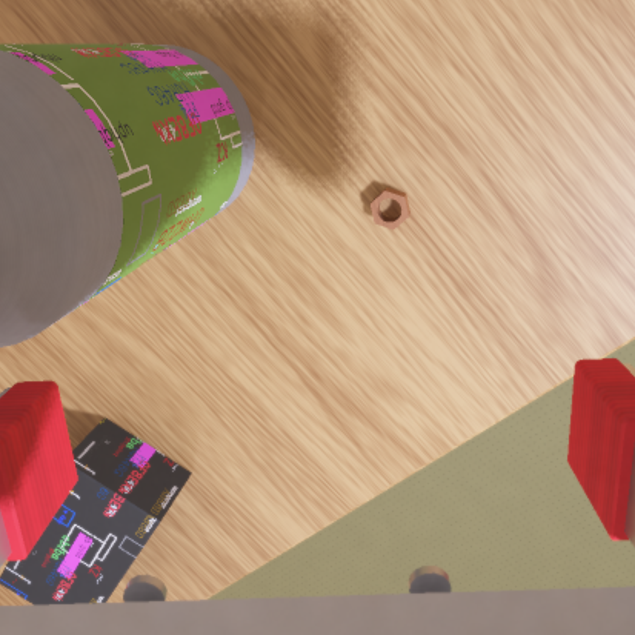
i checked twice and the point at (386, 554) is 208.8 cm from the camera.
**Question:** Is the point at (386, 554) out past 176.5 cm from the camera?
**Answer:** Yes

